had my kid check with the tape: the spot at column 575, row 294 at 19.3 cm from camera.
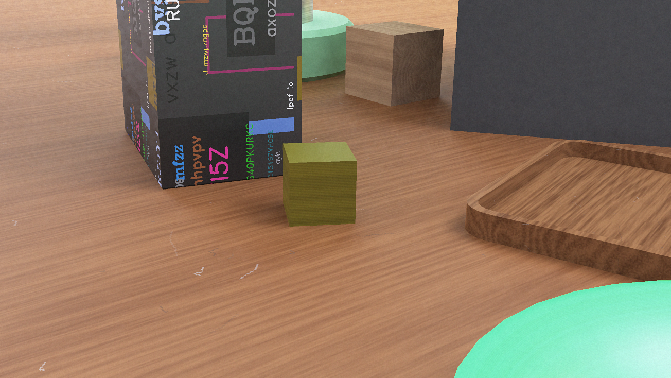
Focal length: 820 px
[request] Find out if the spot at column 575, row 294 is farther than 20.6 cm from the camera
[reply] no
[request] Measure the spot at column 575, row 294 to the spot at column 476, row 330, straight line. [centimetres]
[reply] 3.1 cm
